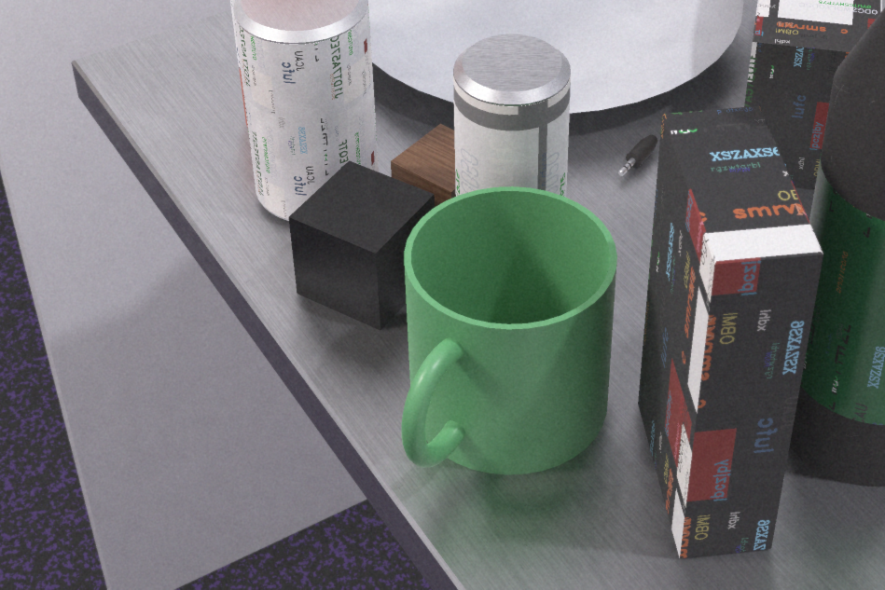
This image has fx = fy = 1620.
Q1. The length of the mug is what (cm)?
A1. around 12.8cm

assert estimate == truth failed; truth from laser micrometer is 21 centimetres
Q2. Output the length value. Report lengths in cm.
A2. 21cm

